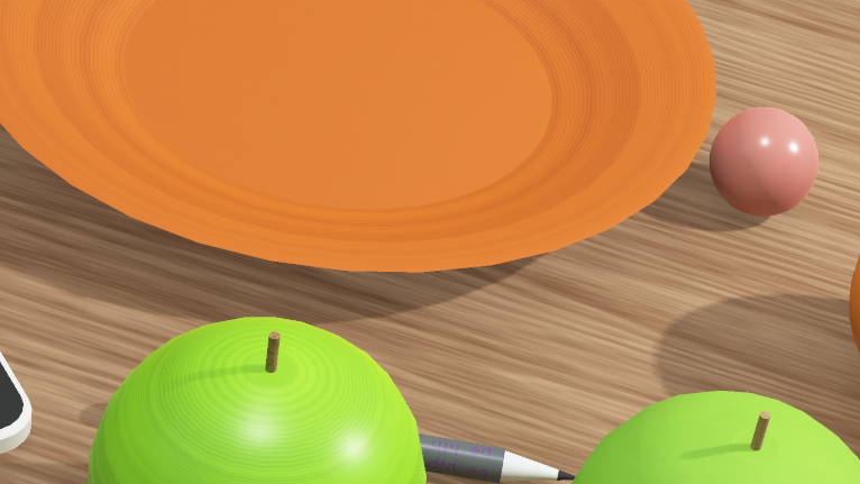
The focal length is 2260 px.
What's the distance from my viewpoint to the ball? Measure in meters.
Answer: 0.68
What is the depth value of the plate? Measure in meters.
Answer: 0.72
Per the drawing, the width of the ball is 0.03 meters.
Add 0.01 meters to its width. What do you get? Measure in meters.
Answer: 0.04
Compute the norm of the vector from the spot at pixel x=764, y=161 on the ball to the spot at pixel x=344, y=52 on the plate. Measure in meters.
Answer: 0.13
